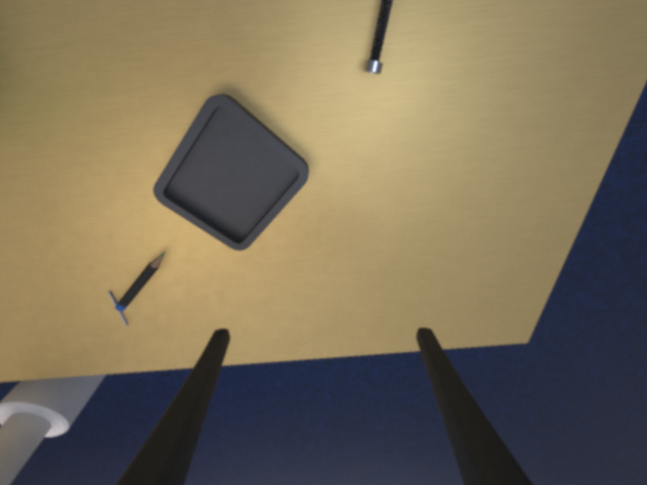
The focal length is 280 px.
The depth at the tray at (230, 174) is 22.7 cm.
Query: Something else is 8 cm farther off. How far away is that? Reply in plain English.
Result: Going by the figure you gave, it's 30.7 cm.
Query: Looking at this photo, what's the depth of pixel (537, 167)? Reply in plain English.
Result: The camera is separated from pixel (537, 167) by 23.4 cm.
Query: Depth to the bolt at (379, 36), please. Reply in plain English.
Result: Seen from the camera, the bolt at (379, 36) lies at a depth of 17.6 cm.
